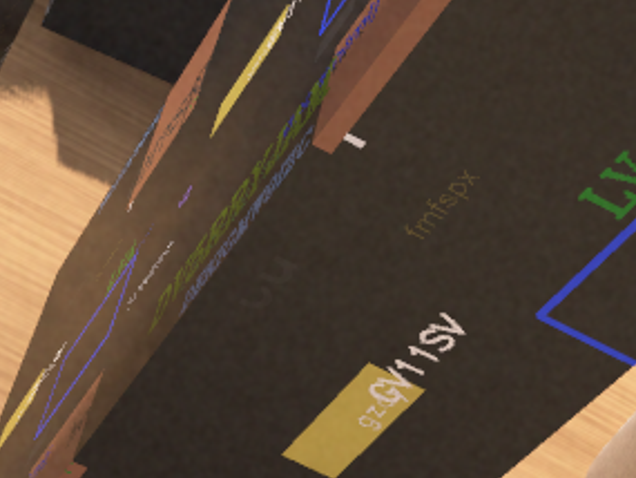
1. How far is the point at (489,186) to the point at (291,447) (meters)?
About 0.045 metres, straight-line.
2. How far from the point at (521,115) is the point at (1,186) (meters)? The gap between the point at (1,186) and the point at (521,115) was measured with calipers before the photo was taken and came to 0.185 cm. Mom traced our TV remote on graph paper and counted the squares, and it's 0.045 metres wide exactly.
Roughly 0.185 metres. The 0.185 cm figure must have the wrong number or unit.
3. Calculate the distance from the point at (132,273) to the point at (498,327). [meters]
Around 0.065 metres.
